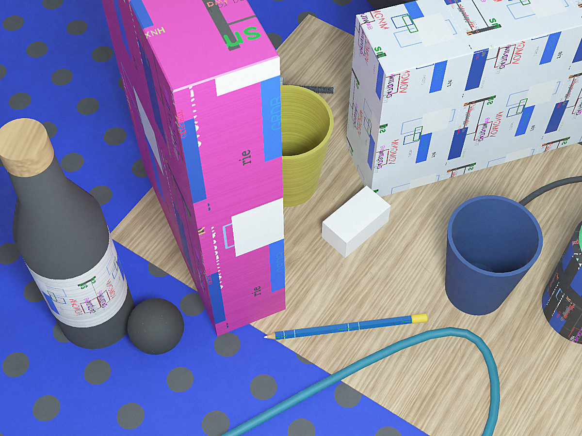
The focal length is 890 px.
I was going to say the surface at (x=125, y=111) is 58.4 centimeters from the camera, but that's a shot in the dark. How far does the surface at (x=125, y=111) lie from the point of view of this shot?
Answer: Roughly 81.3 centimeters from the viewpoint.
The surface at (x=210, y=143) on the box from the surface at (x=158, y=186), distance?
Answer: I'd say 23.1 centimeters.
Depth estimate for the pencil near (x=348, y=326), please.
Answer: About 69 centimeters.
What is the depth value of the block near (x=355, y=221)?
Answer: It's roughly 72 centimeters from the lens.
